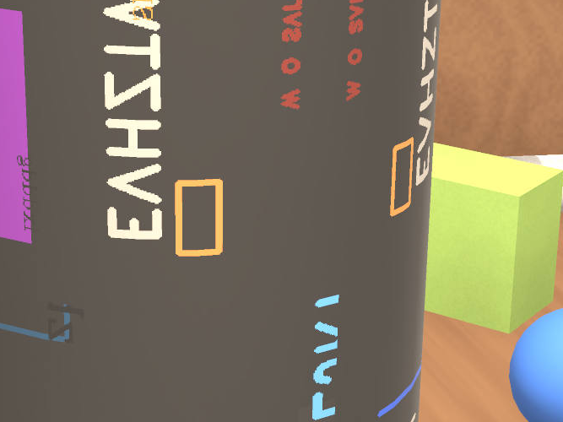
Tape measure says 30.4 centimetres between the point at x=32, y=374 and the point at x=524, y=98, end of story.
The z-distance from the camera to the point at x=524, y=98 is 49.5 centimetres.
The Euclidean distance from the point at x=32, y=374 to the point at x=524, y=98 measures 30.4 centimetres.
